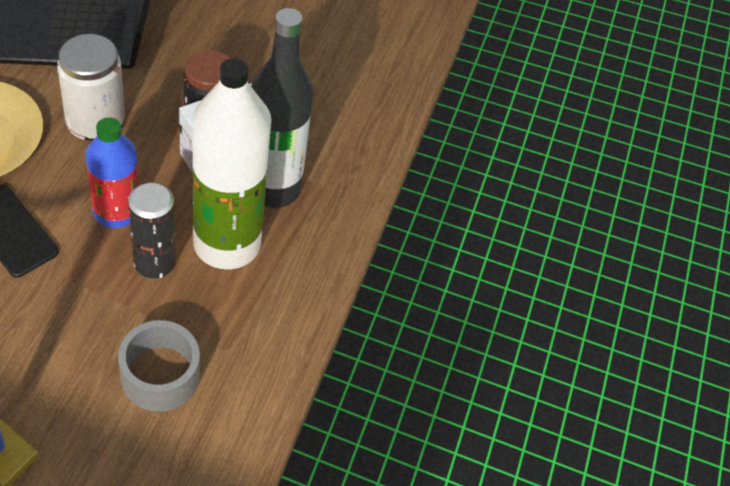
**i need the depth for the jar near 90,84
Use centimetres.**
Approximately 136 centimeters.

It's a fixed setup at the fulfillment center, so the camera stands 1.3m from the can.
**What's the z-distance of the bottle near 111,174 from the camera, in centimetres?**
135 centimeters.

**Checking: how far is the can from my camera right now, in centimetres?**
130 centimeters, as you mentioned.

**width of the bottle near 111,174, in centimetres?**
6 centimeters wide.

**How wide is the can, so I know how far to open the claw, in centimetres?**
5 centimeters

